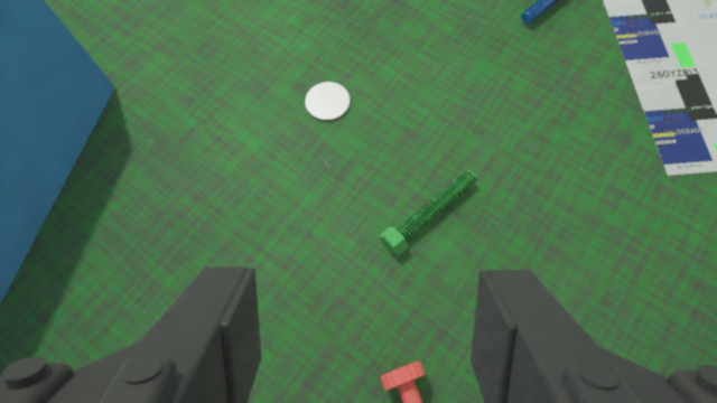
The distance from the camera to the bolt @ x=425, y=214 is 18 cm.
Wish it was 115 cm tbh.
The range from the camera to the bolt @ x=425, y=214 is 18 cm.
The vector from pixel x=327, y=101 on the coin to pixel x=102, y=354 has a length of 13 cm.
